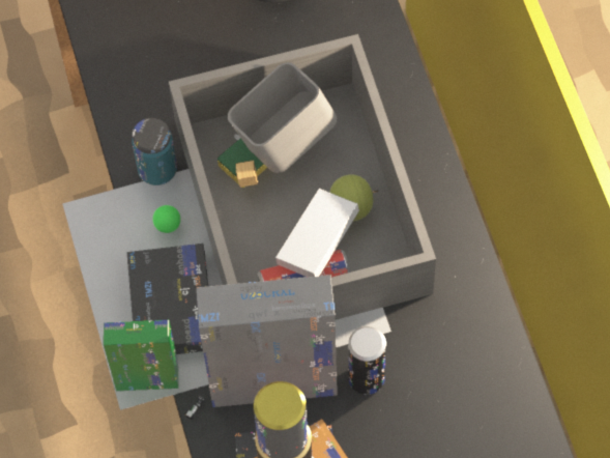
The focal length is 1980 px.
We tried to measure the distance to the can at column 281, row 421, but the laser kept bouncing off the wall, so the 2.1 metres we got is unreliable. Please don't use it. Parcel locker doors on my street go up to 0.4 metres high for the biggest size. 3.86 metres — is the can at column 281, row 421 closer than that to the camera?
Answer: Yep.
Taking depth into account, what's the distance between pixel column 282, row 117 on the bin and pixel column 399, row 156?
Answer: 0.22 metres.
